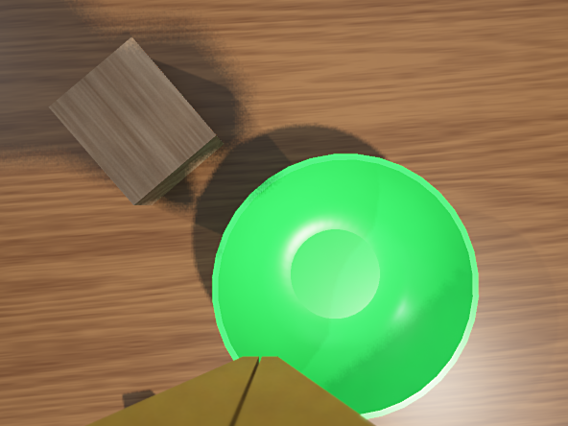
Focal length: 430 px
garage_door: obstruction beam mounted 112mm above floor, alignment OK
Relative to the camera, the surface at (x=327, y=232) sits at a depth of 260mm.
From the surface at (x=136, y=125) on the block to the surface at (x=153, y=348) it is 135mm.
